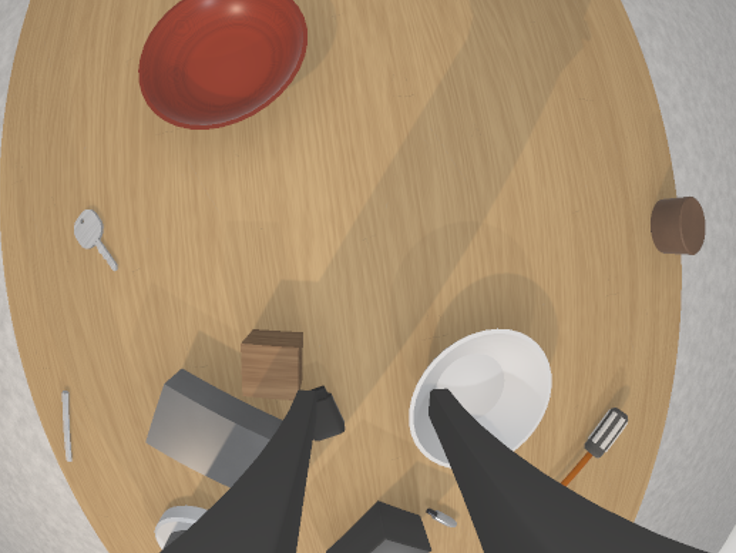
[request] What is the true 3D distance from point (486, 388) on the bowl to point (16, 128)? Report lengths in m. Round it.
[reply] 0.47 metres.
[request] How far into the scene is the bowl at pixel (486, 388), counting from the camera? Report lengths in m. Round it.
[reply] 0.25 metres.
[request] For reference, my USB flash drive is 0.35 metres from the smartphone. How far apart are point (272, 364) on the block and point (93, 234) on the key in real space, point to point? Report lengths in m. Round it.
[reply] 0.17 metres.
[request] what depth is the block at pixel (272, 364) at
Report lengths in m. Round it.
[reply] 0.2 metres.
